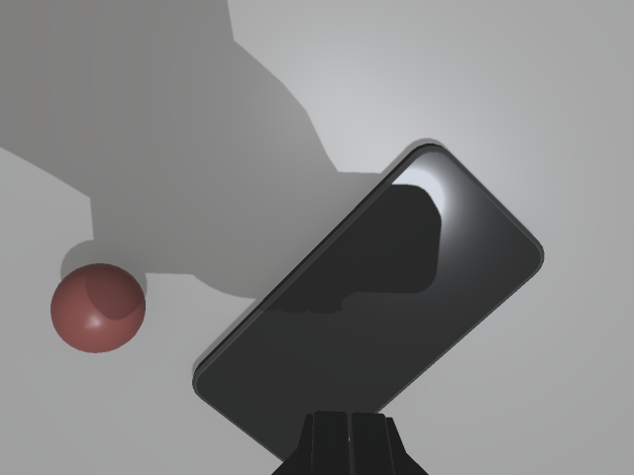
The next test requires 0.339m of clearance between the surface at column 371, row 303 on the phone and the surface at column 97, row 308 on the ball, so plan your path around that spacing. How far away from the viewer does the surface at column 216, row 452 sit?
That's 0.262m.
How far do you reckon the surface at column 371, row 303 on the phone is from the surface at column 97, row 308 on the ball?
Looks like 0.101m.
